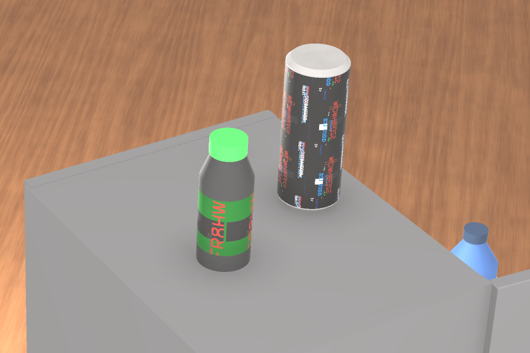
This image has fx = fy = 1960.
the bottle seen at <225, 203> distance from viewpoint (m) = 1.5
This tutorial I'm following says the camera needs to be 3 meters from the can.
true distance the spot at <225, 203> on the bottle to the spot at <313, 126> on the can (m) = 0.1
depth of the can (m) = 1.6
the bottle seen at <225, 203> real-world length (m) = 0.1
